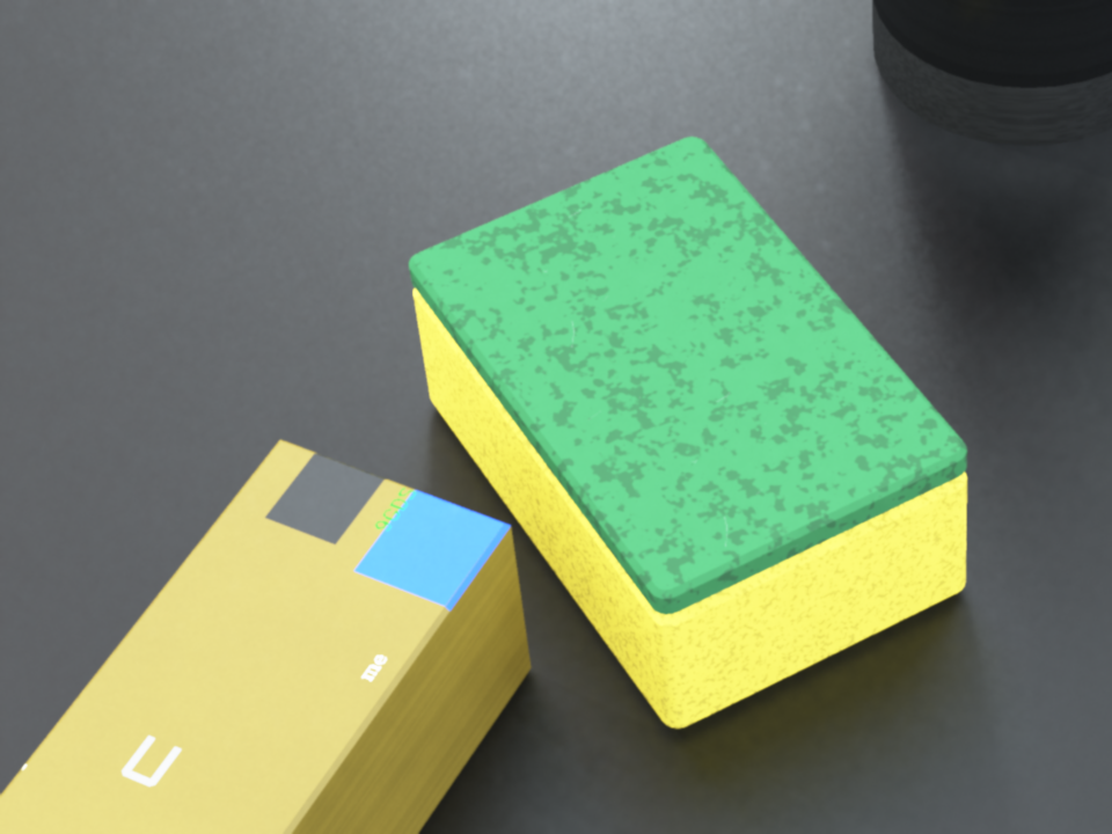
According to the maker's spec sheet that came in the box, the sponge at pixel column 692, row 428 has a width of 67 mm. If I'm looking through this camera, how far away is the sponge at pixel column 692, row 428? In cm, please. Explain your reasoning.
Real size ≈ 6.7 cm (as stated)
Edge pixels: (529, 536), (847, 307)
Apparent size = √((847 − 529)² + (536 − 307)²) = 392 px
Focal length ≈ 3400 px
Distance from the camera = focal length × real size ÷ apparent size = 3400 × 6.7 ÷ 392 = 58.1 cm
